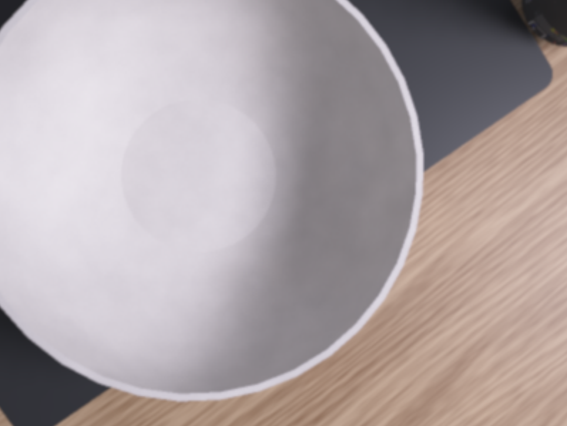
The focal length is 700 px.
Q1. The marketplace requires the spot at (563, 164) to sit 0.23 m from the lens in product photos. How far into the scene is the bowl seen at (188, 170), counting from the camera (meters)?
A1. ~0.365 m

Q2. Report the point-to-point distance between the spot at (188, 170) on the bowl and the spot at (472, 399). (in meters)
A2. ~0.203 m

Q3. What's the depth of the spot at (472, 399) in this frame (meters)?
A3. ~0.392 m

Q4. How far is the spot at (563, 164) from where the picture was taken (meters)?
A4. ~0.397 m

